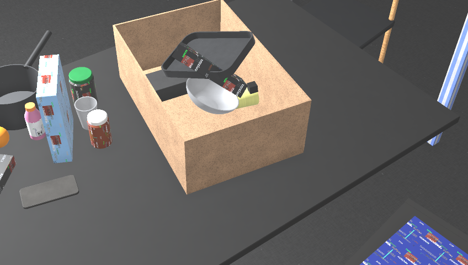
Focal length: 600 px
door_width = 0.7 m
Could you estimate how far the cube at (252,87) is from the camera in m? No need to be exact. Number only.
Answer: 1.9
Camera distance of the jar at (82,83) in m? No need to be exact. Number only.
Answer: 1.9
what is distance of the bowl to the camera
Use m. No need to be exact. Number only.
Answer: 2
